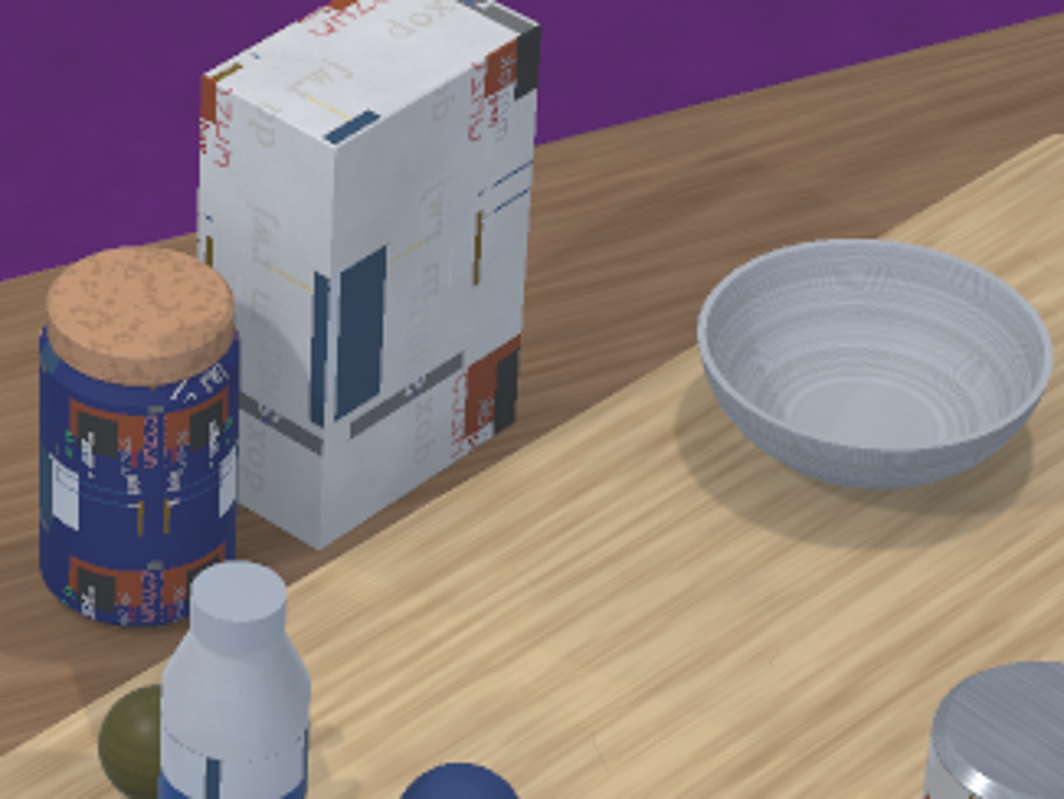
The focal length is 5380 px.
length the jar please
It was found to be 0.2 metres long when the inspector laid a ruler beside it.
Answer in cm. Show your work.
Physical span = 20.0 cm, as given
Answer: 20.0 cm
